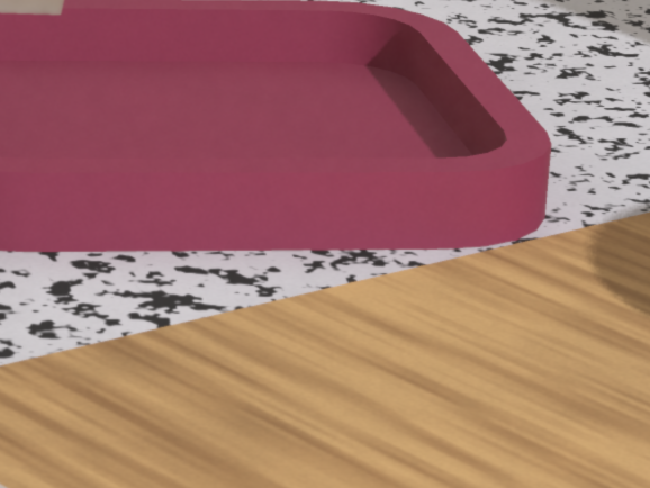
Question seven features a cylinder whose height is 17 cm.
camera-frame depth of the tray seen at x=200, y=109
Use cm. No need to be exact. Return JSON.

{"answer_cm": 58}

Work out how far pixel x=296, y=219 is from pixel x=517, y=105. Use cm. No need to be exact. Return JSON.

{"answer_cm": 6}

